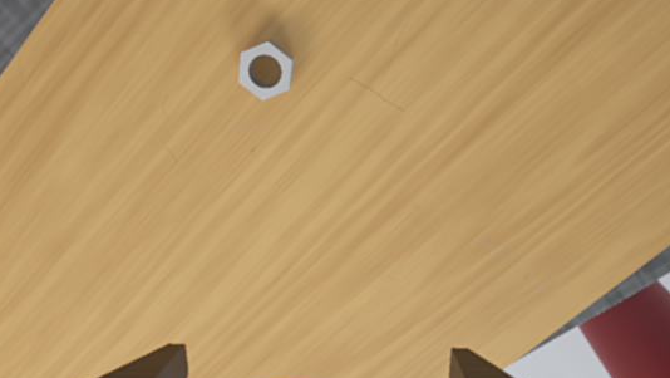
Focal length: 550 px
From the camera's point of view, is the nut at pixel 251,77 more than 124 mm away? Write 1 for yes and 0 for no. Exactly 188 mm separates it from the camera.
1
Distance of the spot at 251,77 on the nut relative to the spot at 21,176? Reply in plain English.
I get 99 mm.
